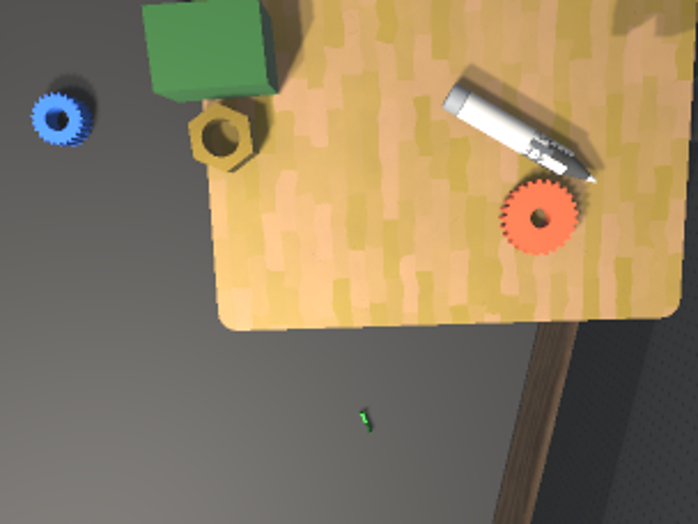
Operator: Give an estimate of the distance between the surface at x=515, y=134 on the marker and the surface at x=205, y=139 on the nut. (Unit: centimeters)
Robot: About 20.4 cm.
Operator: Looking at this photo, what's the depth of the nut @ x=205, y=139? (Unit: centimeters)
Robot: 36.7 cm from the camera.
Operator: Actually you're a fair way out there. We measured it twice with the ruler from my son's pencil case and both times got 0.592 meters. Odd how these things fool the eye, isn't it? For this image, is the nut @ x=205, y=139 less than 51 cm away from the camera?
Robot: no
